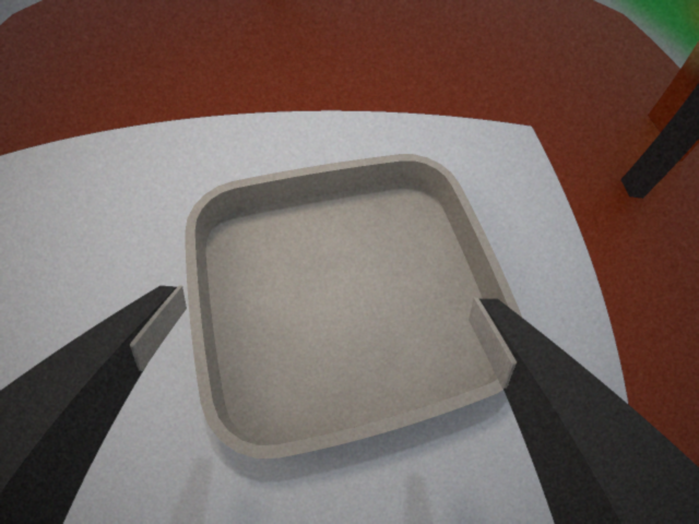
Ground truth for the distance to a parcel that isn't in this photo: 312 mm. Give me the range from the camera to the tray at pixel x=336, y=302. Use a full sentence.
The distance from the camera to the tray at pixel x=336, y=302 is 238 mm.
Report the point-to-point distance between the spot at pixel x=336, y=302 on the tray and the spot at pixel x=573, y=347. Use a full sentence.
The 3D distance between the spot at pixel x=336, y=302 on the tray and the spot at pixel x=573, y=347 comes to 187 mm.
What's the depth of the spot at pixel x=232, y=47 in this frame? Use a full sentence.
The z-distance from the camera to the spot at pixel x=232, y=47 is 1619 mm.
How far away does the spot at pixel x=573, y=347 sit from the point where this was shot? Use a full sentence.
The scene depth at the spot at pixel x=573, y=347 is 235 mm.
